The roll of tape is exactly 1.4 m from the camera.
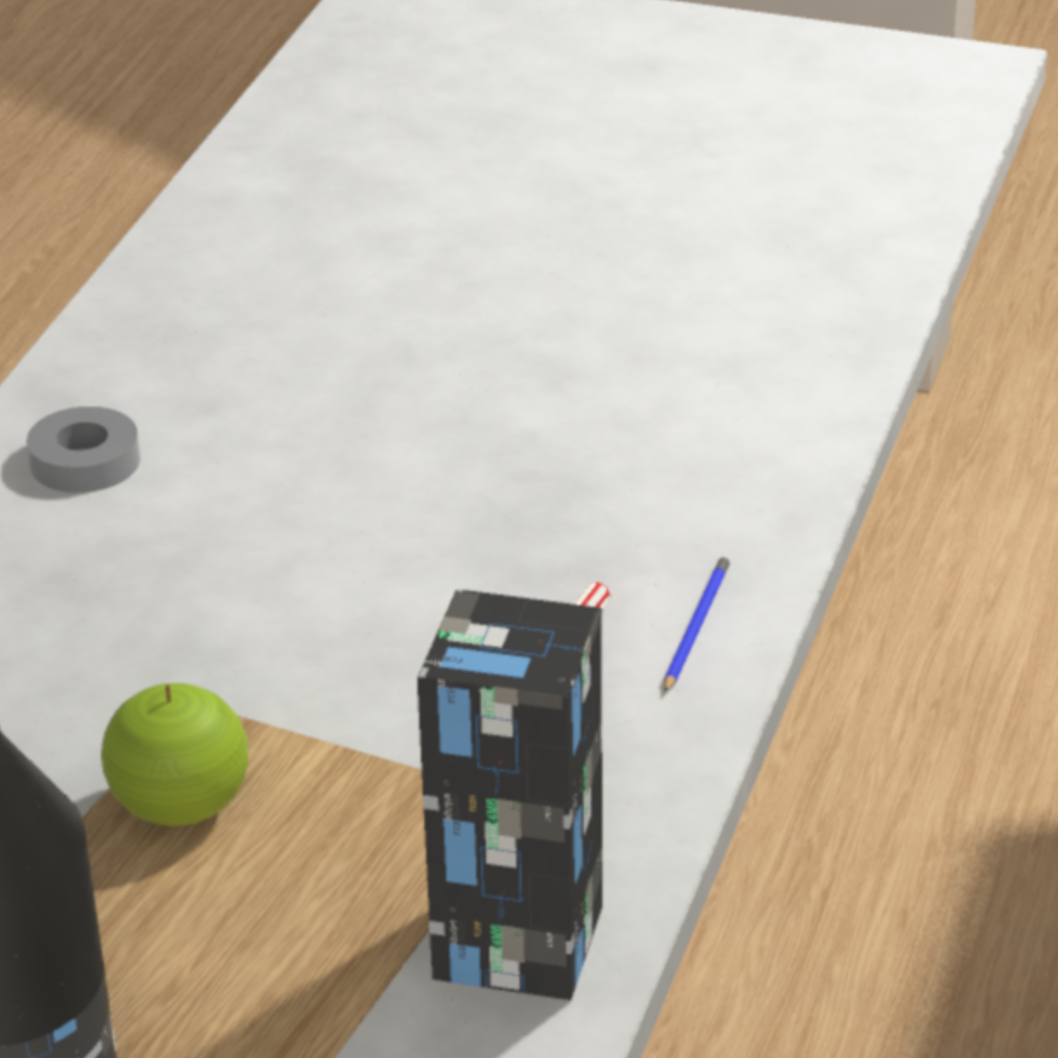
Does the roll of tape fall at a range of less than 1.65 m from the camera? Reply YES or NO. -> YES
